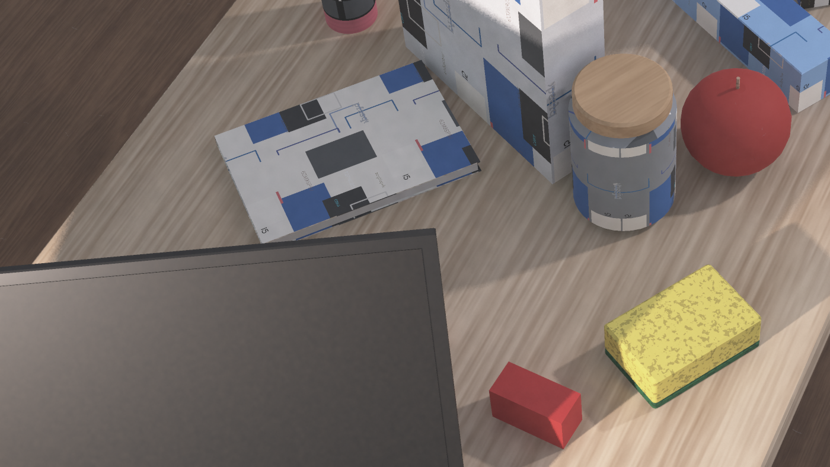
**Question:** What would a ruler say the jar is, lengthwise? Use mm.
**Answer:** Along its longest axis, the jar measures 129 mm.

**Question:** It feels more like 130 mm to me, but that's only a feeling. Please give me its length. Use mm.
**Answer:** The longest visible dimension of the jar is 129 mm.

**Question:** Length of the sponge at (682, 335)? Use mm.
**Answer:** The longest visible dimension of the sponge at (682, 335) is 94 mm.

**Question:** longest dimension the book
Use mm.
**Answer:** The true length of the book, not its pixel size, is 173 mm.

